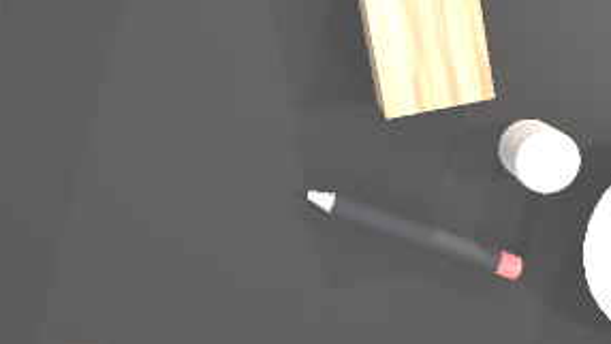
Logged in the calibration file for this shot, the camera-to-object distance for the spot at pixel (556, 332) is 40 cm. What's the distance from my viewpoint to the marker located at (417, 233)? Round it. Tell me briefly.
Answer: Depth: 38 cm.
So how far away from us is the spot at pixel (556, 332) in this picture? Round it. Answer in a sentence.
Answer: It's 40 cm, as stated.
